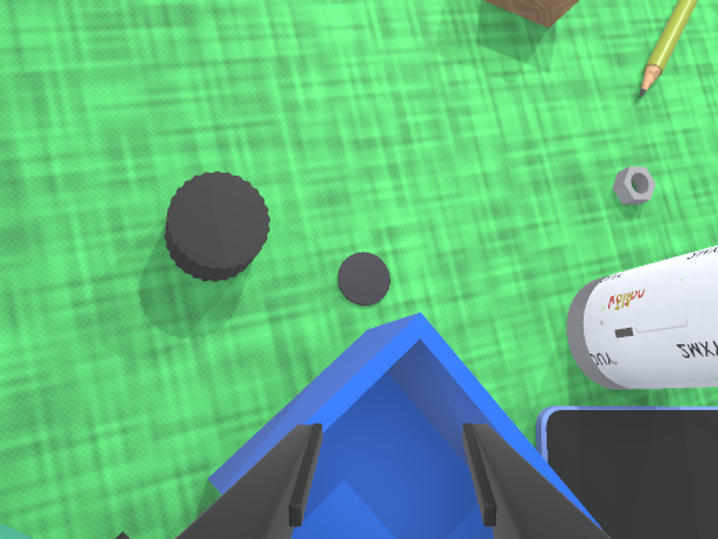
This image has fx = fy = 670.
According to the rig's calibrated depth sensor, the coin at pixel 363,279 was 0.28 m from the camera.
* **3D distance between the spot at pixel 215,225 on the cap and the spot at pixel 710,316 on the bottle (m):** 0.17
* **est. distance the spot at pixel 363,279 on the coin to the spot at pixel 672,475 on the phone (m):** 0.17
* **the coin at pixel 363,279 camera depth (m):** 0.28
